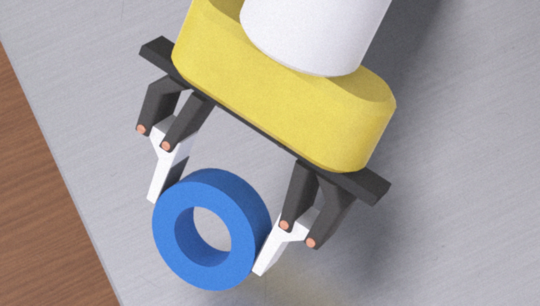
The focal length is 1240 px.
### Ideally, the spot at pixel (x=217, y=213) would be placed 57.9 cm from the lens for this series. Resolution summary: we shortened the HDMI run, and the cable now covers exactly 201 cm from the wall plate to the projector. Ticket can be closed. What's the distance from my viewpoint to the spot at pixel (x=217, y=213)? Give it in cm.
59.6 centimetres

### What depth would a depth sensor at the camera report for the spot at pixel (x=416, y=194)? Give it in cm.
77.3 centimetres

